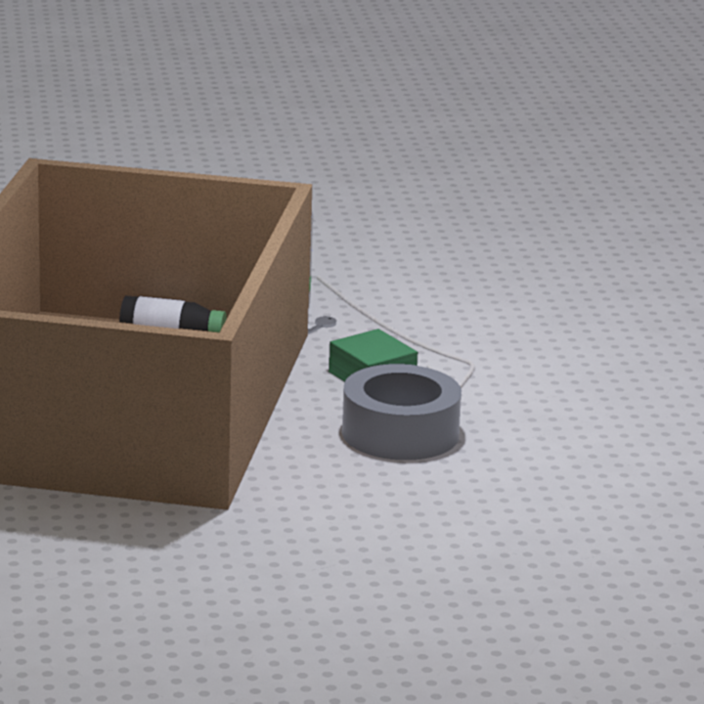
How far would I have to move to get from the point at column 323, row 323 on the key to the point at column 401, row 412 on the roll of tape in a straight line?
Around 31 cm.
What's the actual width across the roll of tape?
Around 11 cm.
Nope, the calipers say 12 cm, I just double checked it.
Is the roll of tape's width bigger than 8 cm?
Yes.
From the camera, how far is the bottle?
Around 295 cm.
